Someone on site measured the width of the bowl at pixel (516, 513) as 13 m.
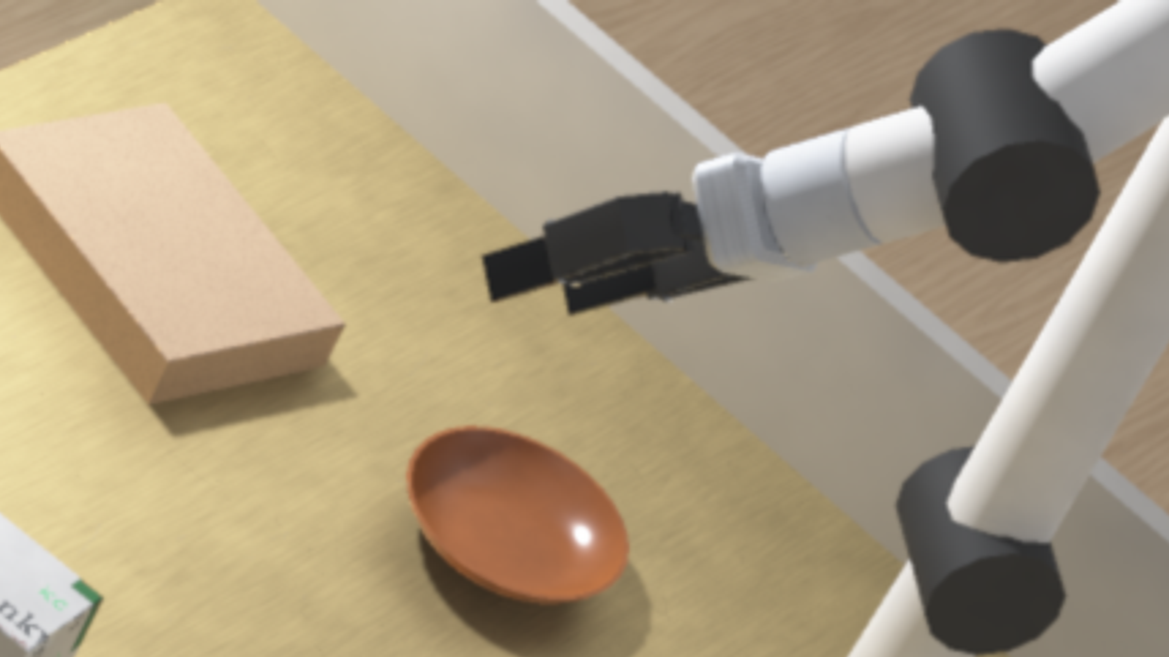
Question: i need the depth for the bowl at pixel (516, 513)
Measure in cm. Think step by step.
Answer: 13 m can't be right, so I'll go by the picture.
Physical span ≈ 13.2 cm
Opposite edges: (410, 463), (622, 569)
Span in pixels = sqrt((622 - 410)^2 + (569 - 463)^2) = 237 px
Focal length ≈ 5400 px
Depth = focal length * physical span / span in pixels = 5400 * 13.2 / 237 = 300.8 cm
